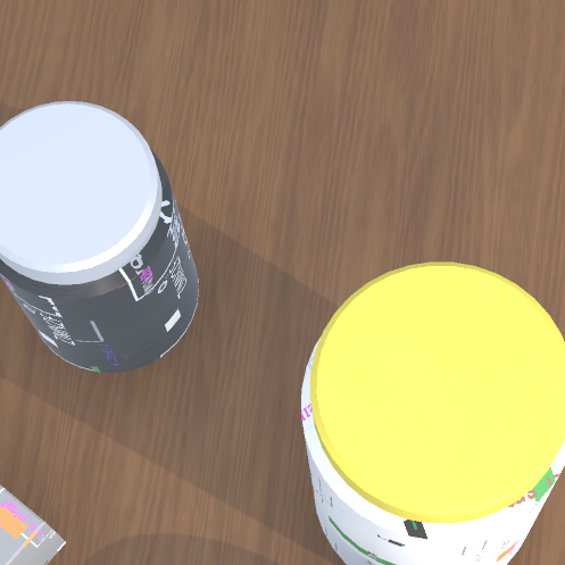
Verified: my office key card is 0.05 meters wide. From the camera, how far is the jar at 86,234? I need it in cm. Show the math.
Real size ≈ 6.3 cm
Edge pixels: (8, 288), (169, 183)
Apparent size = √((169 - 8)² + (288 - 183)²) = 192 px
Focal length ≈ 1500 px
Depth = focal length · real size / apparent size = 1500 · 6.3 / 192 = 49.2 cm
